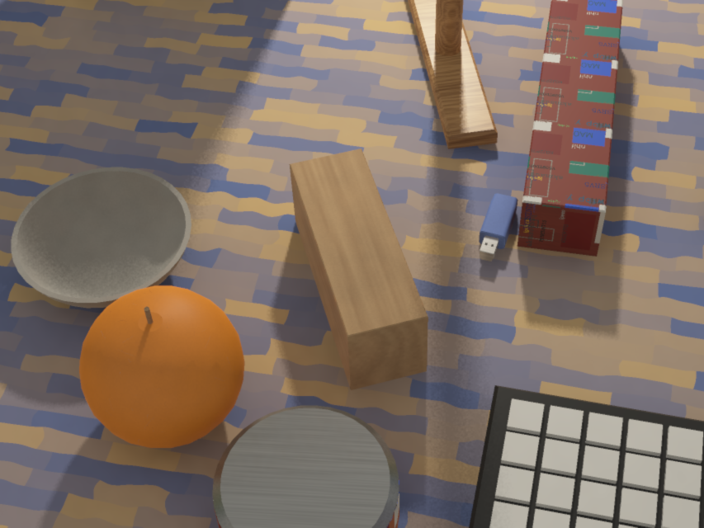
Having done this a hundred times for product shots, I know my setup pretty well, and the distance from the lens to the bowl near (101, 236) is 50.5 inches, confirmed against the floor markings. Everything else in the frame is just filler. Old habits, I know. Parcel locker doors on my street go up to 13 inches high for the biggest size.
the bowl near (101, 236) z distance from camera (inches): 50.5
